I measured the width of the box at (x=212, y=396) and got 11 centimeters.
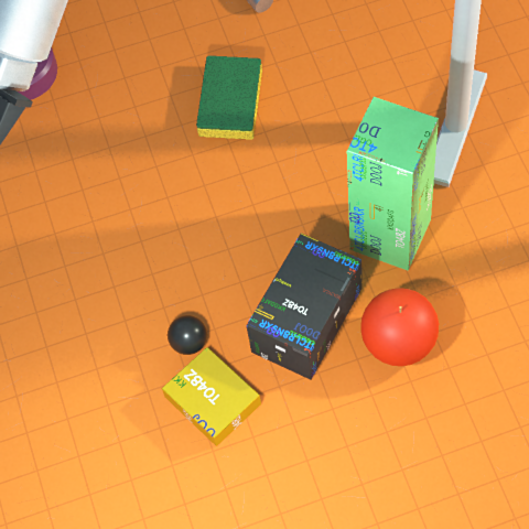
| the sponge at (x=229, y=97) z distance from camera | 212 centimeters |
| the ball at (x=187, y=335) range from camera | 191 centimeters |
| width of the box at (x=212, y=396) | 11 centimeters |
